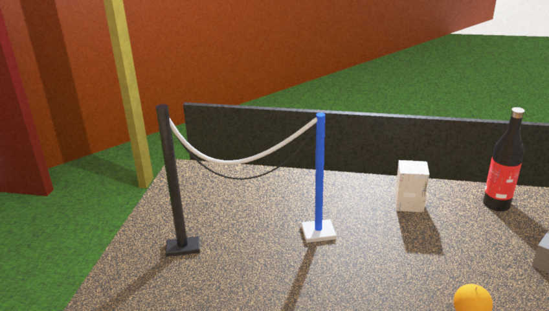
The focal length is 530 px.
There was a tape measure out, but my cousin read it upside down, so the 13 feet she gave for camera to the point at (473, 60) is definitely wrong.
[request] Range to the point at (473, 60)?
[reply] 15.9 feet
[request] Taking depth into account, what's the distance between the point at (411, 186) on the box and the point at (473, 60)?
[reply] 12.5 feet
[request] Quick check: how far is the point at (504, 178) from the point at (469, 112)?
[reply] 8.7 feet
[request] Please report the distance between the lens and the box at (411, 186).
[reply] 4.8 feet
